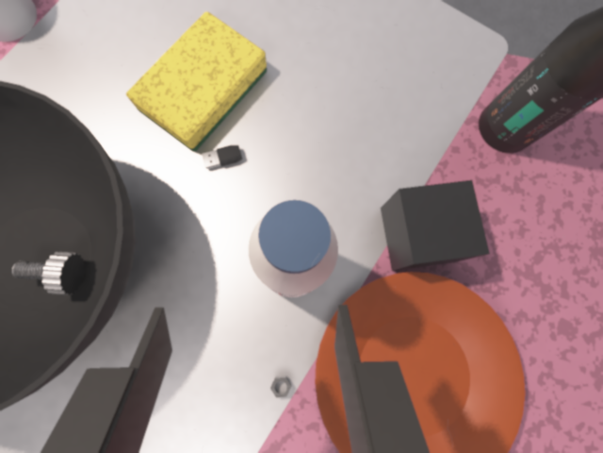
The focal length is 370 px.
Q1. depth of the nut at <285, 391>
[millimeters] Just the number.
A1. 253

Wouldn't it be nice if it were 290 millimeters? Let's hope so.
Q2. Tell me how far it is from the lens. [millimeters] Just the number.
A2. 253

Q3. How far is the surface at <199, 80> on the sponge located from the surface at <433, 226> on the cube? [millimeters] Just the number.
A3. 203

